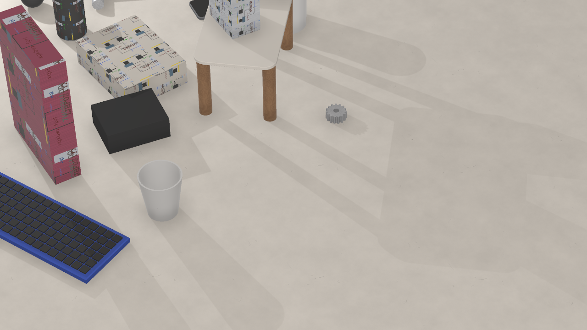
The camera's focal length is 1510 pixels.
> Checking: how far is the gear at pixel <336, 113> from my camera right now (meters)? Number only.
3.11
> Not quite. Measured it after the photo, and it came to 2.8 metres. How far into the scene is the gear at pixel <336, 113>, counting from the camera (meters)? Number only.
2.8
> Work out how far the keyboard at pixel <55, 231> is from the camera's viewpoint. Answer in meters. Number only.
2.58
